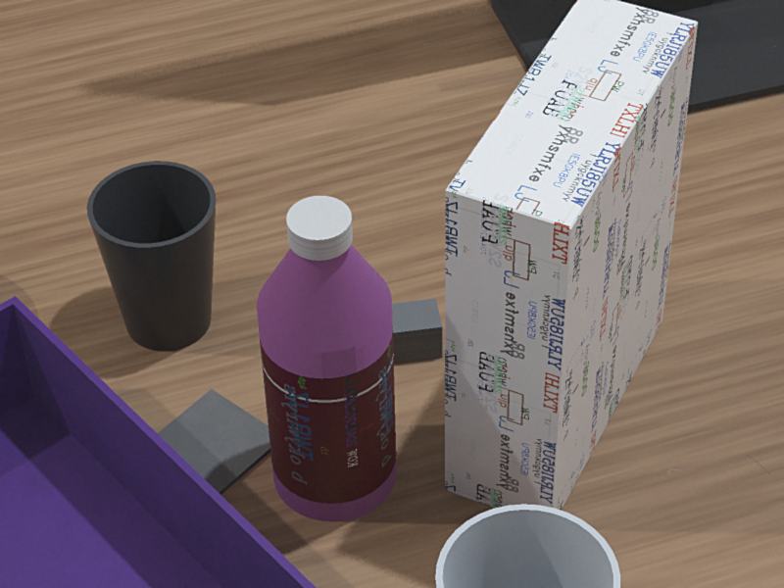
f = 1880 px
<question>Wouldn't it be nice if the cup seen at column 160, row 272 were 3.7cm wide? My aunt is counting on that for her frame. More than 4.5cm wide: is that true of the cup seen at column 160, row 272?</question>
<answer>yep</answer>
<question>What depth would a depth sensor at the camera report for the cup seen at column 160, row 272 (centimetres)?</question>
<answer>about 100.7cm</answer>
